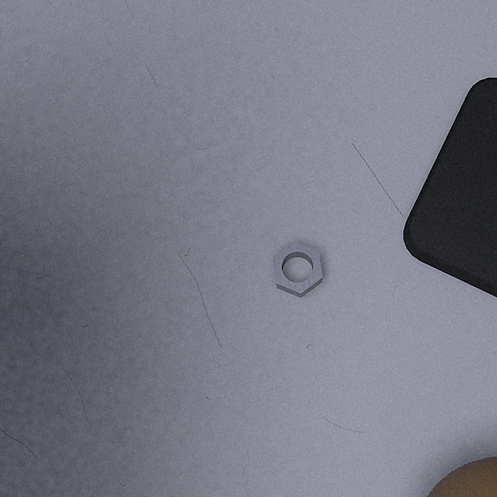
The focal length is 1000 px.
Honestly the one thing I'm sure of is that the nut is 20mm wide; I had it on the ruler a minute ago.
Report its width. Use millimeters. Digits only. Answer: 20
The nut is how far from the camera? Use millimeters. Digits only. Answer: 433
